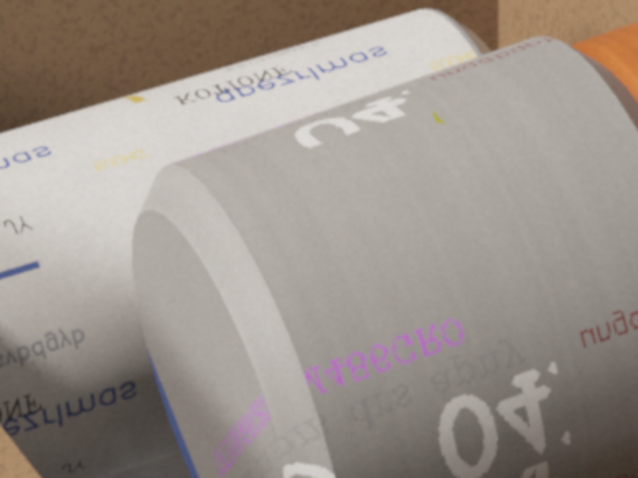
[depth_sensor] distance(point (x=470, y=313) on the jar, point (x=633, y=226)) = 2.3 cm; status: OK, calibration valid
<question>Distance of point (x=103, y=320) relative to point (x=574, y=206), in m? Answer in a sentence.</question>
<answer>I get 0.076 m.</answer>
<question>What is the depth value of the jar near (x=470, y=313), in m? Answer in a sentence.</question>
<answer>It's 0.602 m away.</answer>
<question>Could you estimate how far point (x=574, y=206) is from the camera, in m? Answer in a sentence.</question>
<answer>The depth is 0.608 m.</answer>
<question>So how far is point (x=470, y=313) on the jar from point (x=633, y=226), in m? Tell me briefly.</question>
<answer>Straight line: 0.023 m.</answer>
